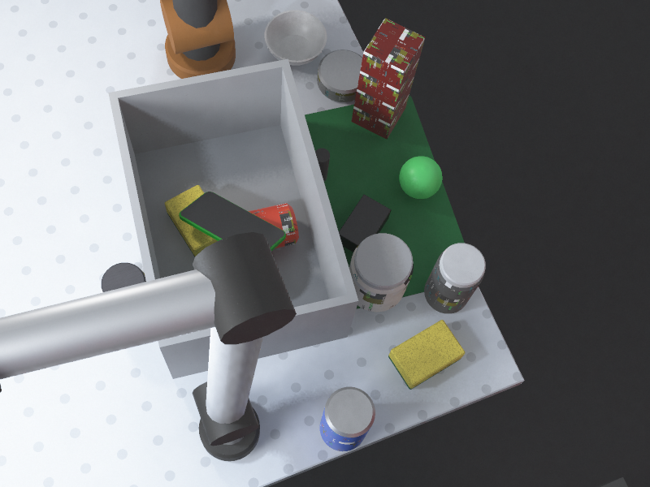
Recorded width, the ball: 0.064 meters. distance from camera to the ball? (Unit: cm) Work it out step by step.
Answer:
Real size = 6.4 cm (your figure)
Edges: (399, 177), (441, 177)
Size in the image = 441 - 399 = 42 px
Focal length ≈ 870 px
Distance = focal length · real size / size in the image = 870 · 6.4 / 42 = 132.6 cm
